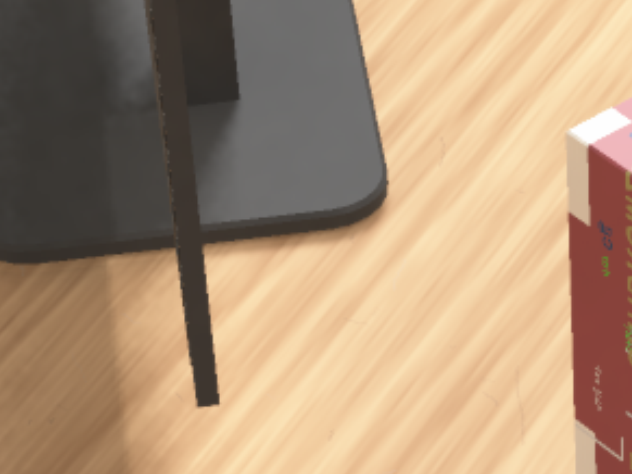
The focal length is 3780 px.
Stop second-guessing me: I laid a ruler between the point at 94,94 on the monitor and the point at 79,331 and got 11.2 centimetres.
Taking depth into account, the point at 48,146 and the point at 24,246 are 5.1 centimetres apart.
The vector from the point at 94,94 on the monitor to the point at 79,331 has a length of 11.2 centimetres.
